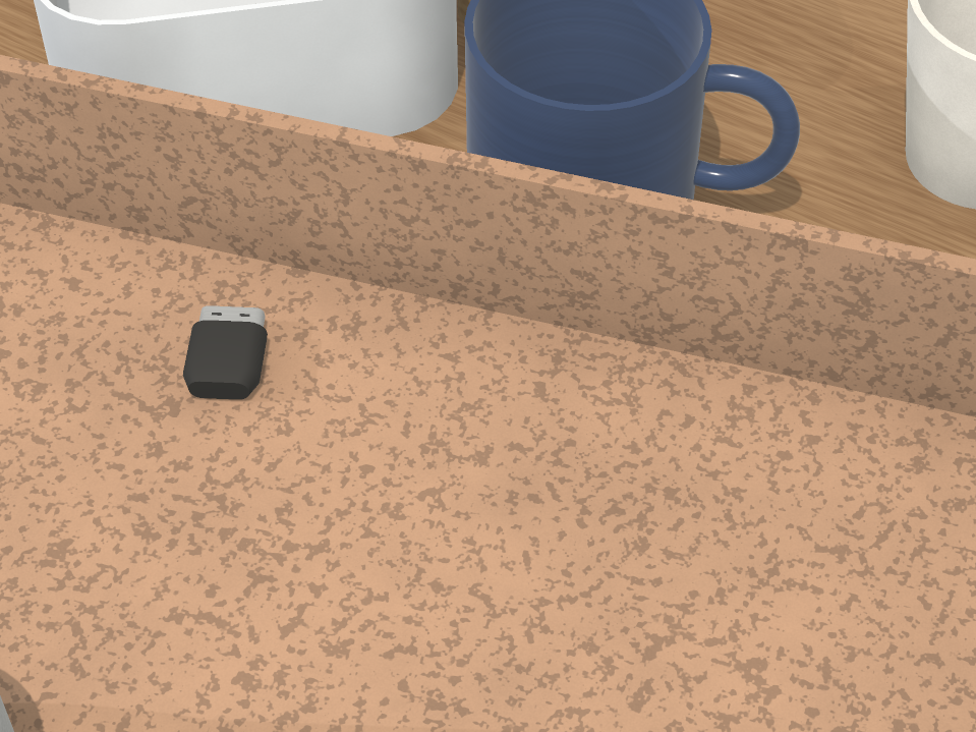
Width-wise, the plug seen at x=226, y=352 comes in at 27 millimetres.
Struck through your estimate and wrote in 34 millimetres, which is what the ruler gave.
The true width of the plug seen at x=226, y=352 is 34 millimetres.
